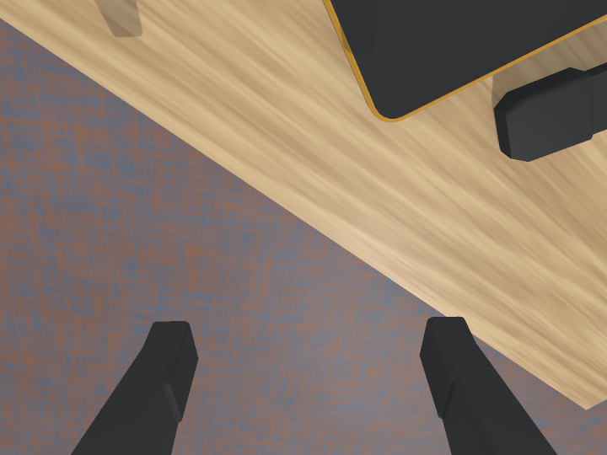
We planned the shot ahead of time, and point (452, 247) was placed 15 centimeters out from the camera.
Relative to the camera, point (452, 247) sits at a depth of 15 centimeters.
